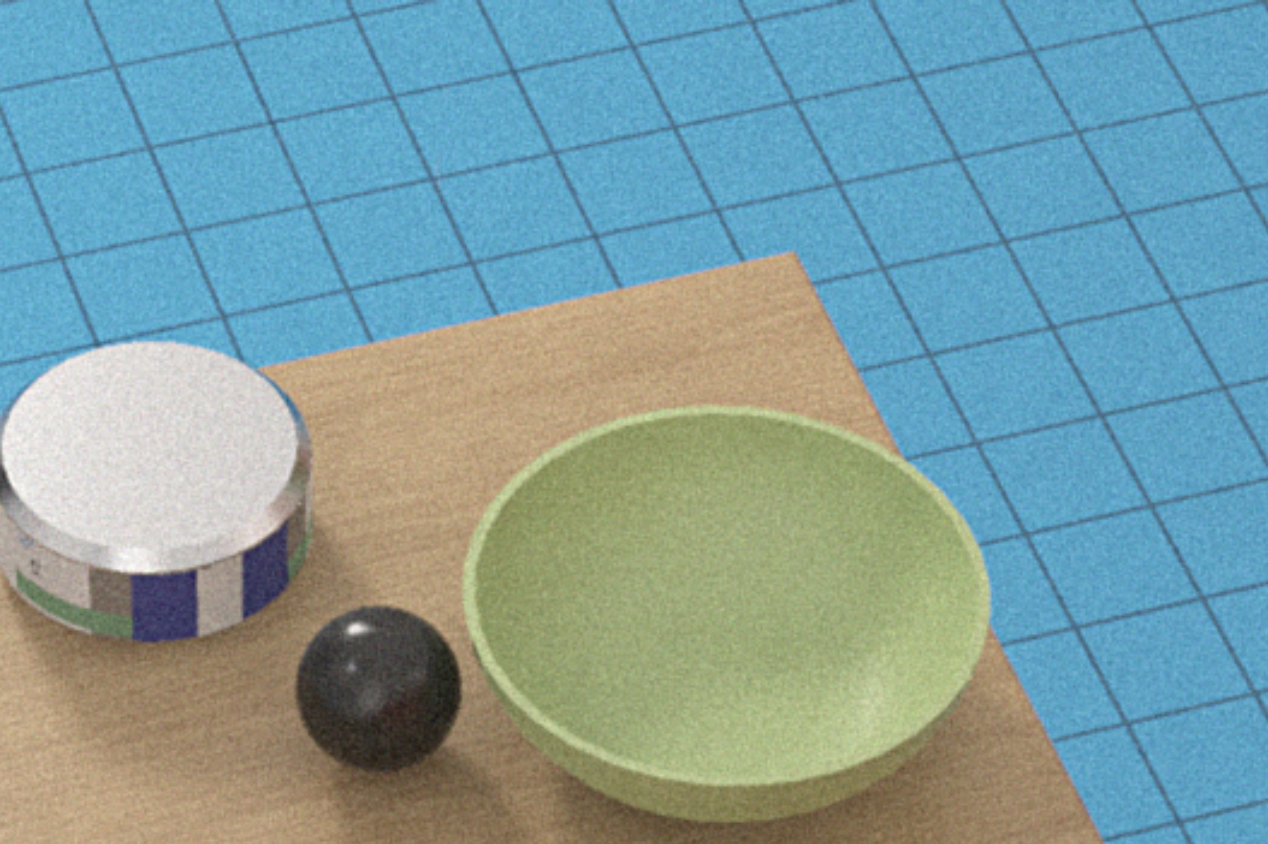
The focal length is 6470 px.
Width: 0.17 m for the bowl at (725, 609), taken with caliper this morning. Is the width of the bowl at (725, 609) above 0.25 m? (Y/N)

N

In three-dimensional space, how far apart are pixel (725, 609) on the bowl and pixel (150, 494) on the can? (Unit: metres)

0.2 m

